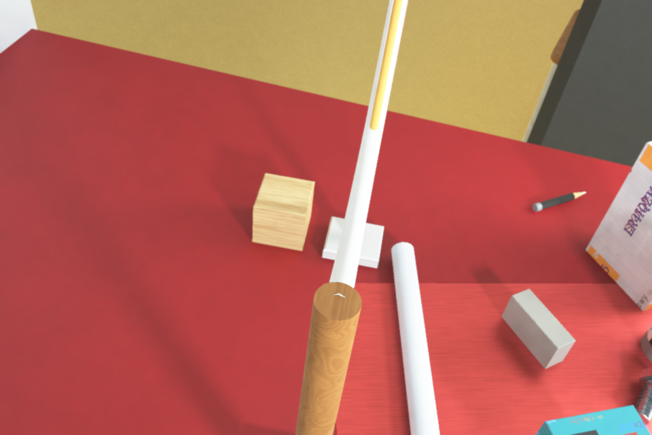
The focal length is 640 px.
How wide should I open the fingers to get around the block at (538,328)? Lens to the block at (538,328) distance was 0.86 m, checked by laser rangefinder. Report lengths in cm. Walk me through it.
Distance = 86.0 cm (your figure)
Endpoints: (521, 341), (552, 315)
Apparent span = sqrt((552 - 521)**2 + (341 - 315)**2) = 40 px
Actual span = distance * apparent span / focal length = 86.0 * 40 / 640 = 5.4 cm
